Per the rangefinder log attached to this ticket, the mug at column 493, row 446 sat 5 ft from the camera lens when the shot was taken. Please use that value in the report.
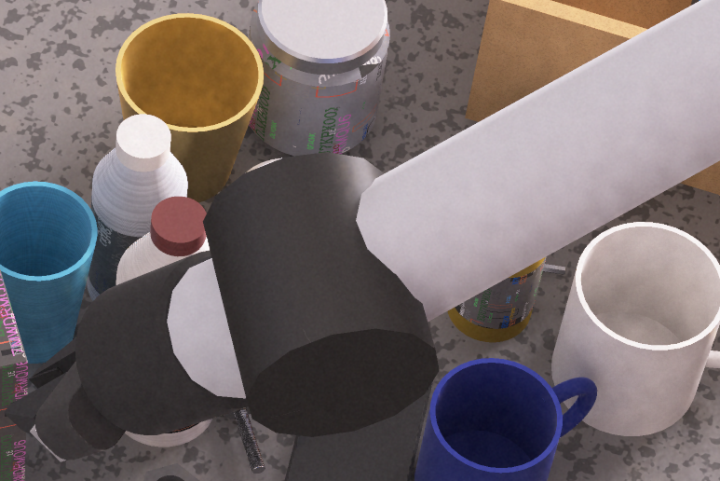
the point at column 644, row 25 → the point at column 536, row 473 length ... 1 ft
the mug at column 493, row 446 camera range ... 5 ft
